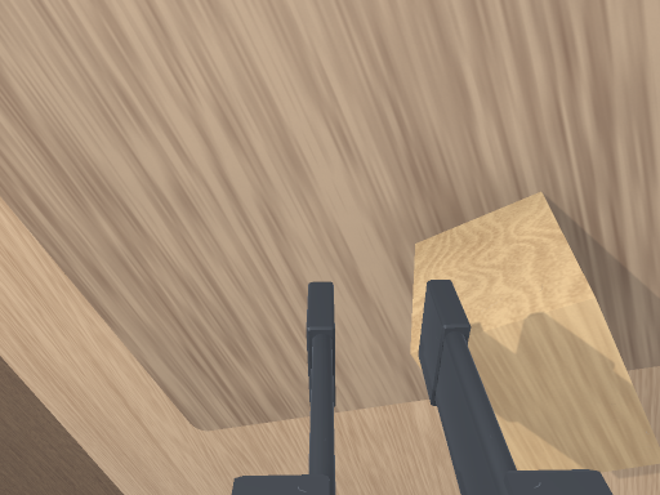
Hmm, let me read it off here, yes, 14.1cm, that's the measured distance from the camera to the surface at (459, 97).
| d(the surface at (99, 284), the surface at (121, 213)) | 4.7cm |
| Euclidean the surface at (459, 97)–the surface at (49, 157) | 16.1cm |
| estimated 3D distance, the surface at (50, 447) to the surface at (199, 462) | 179.3cm |
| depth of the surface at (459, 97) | 14.1cm |
